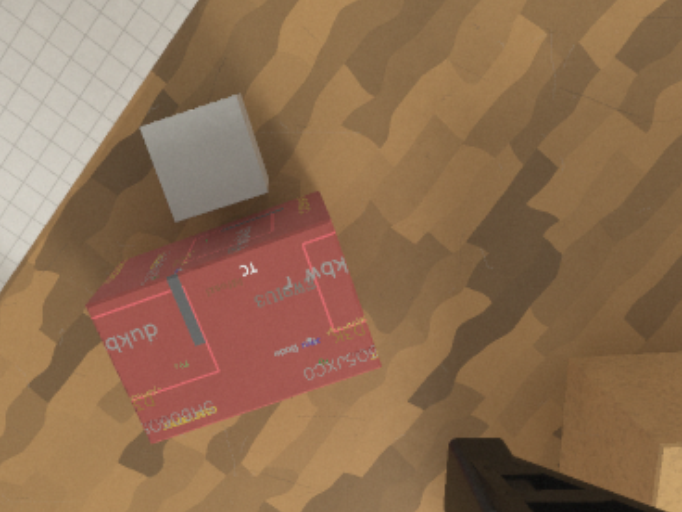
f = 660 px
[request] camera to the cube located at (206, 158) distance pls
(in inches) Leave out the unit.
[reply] 7
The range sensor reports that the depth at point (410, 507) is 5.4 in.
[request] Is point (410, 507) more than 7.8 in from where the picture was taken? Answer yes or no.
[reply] No.
